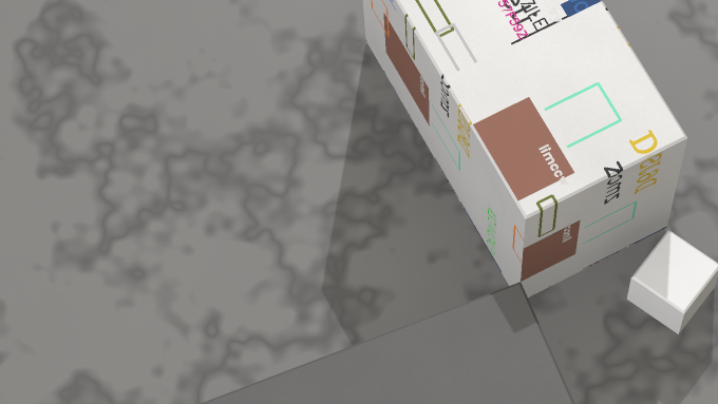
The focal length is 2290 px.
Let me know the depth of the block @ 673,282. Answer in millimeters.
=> 770mm
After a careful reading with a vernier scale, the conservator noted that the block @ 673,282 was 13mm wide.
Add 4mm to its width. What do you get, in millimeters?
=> 17mm
